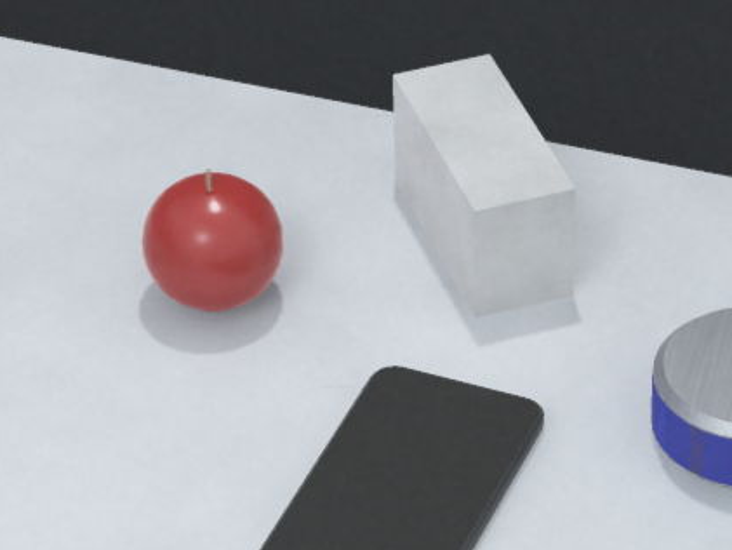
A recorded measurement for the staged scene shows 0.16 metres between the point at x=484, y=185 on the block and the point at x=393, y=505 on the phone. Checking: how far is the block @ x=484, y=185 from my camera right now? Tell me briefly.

It's 1.56 metres away.

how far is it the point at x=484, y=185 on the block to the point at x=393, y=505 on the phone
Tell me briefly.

No need to estimate: it's 0.16 metres.

